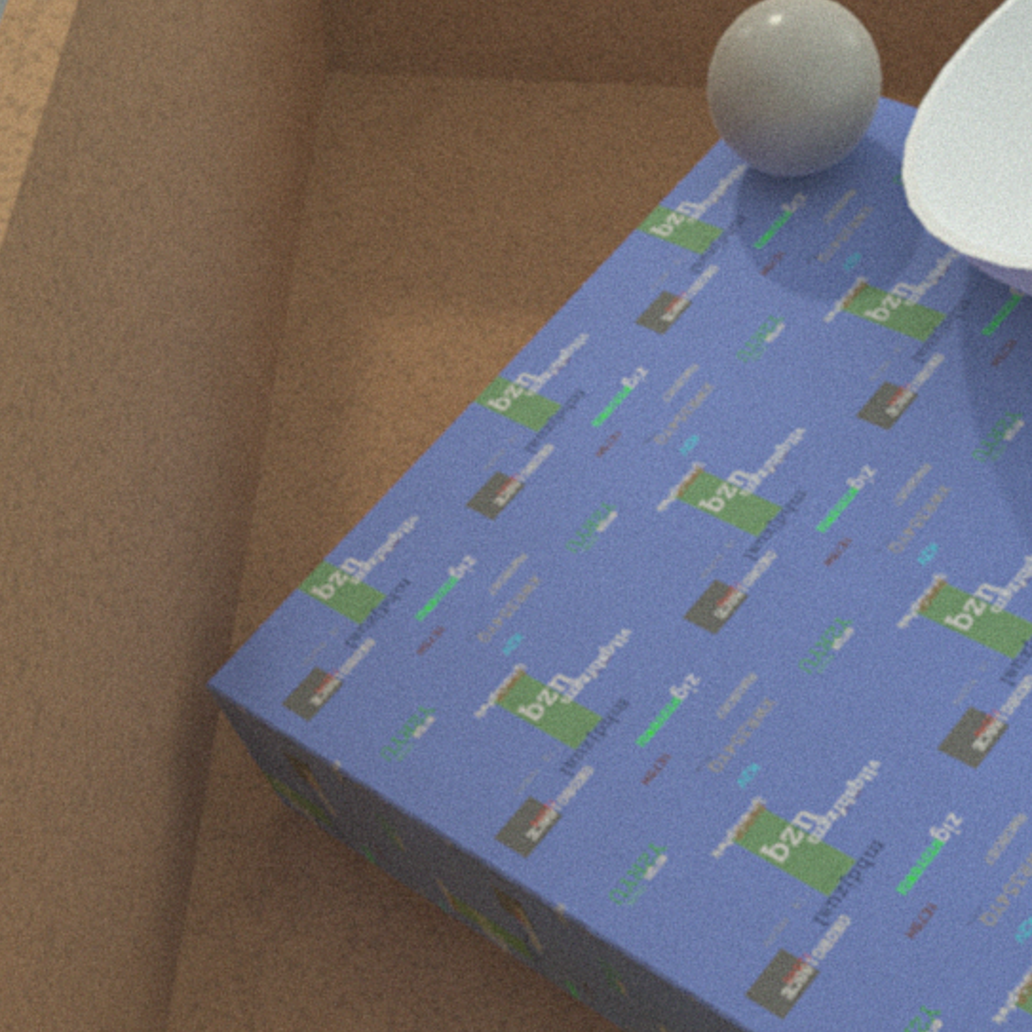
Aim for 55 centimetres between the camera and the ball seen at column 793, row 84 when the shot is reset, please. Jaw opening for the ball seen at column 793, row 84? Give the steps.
Depth ≈ 47.0 cm
Edge pixels: (730, 148), (857, 21)
Size in pixels = √((857 - 730)² + (148 - 21)²) = 180 px
Focal length ≈ 1930 px
Physical size = depth × size in pixels / focal length = 47.0 × 180 / 1930 = 4.4 cm
